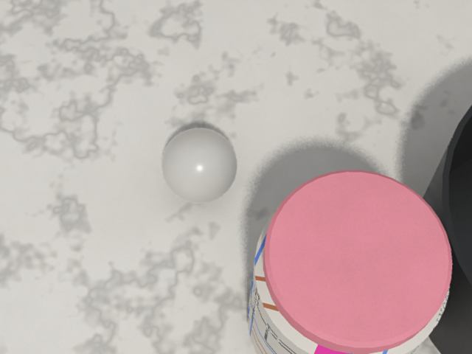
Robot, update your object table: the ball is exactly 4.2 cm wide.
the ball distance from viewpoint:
47.1 cm.
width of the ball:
4.2 cm.
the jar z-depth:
37.3 cm.
